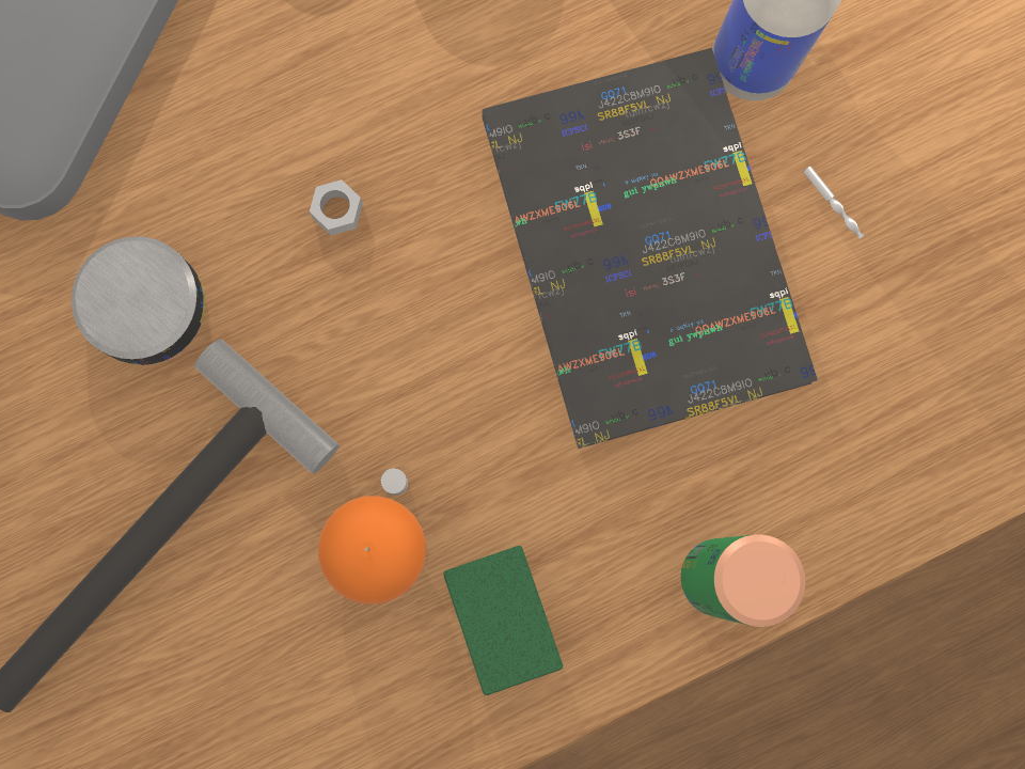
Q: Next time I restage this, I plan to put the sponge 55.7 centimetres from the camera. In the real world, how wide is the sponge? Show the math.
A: Distance from the camera ≈ 83.0 cm
Edge pixels: (463, 633), (542, 606)
Size in pixels = √((542 − 463)² + (633 − 606)²) = 83 px
Focal length ≈ 1260 px
Actual size = distance from the camera × size in pixels ÷ focal length = 83.0 × 83 ÷ 1260 = 5.5 cm
